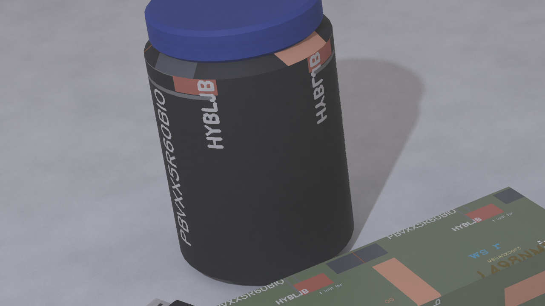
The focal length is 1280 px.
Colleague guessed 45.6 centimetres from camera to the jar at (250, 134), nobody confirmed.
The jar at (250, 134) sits 54.5 centimetres from the camera.
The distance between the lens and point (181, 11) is 55.1 centimetres.
